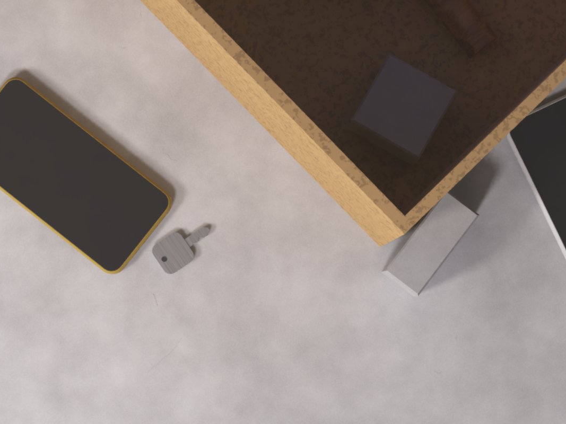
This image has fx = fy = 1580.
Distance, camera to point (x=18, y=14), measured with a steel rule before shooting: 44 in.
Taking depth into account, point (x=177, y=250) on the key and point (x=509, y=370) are 10 in apart.
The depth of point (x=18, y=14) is 44 in.
